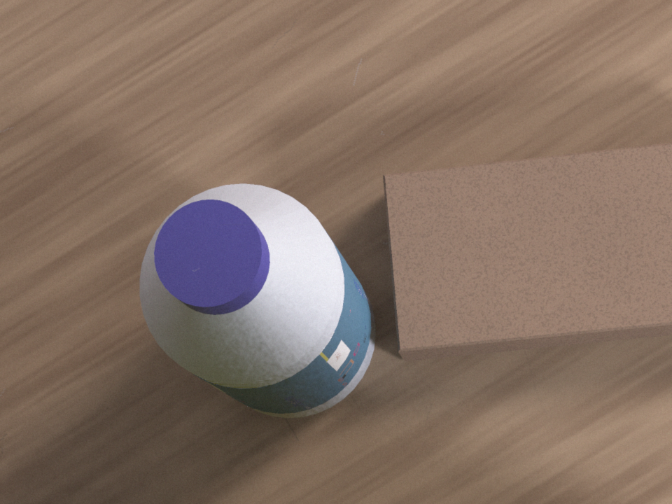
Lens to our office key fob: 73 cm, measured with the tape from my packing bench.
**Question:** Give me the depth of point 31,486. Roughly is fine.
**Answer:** 60 cm

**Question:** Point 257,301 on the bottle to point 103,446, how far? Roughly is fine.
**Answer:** 15 cm

